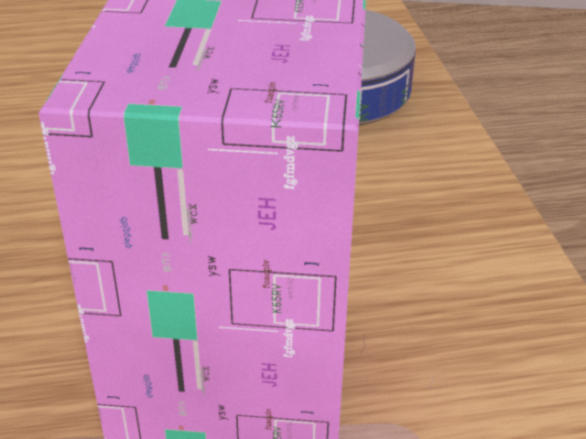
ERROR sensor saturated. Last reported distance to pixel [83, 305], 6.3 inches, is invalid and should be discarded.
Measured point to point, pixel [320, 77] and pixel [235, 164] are 1.1 inches apart.
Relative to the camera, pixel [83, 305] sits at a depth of 8.3 inches.
